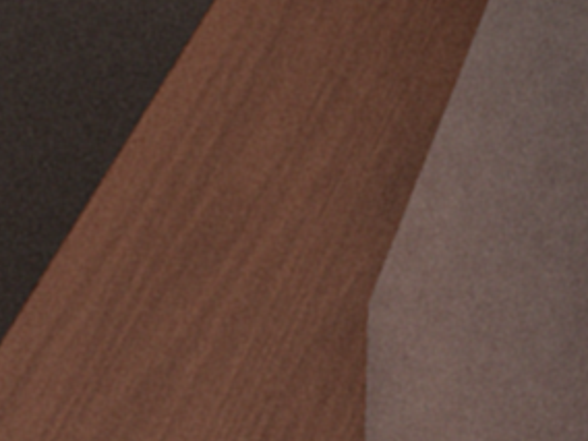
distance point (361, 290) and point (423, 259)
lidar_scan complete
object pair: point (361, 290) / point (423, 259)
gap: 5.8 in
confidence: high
5.8 in.
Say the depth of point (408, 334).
20.7 in.
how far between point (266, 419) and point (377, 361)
2.5 in.
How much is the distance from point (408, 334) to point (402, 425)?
1.5 in.
